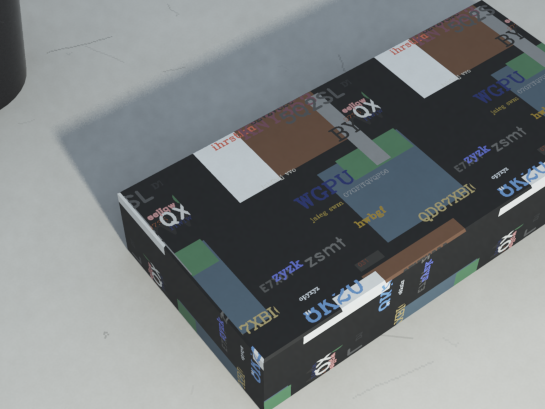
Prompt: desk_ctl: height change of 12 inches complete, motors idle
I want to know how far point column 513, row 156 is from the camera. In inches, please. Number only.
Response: 14.3

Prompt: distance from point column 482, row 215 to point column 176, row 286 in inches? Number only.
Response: 4.3

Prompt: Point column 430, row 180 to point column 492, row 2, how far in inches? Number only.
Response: 6.2

